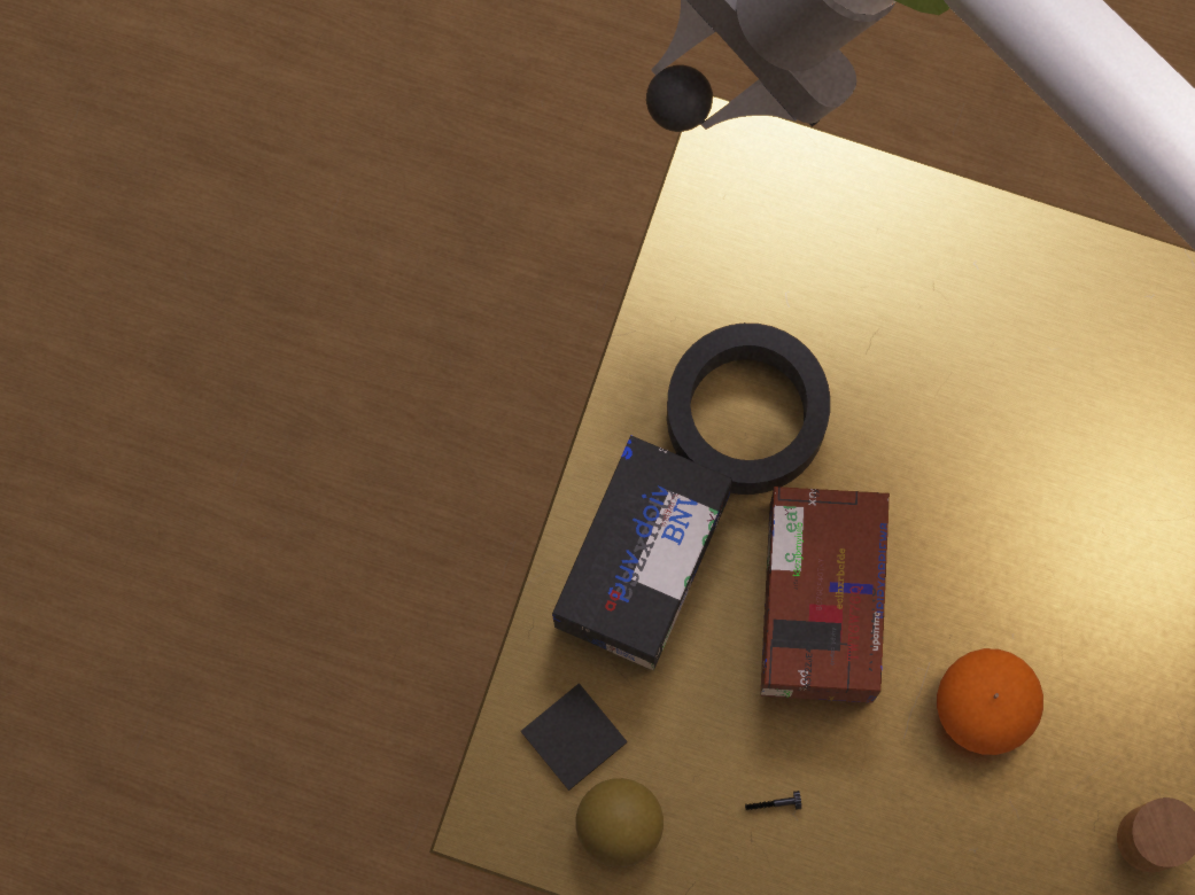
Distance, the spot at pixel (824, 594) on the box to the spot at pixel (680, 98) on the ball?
0.35 metres

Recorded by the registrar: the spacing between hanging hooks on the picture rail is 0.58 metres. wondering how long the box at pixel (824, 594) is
0.13 metres

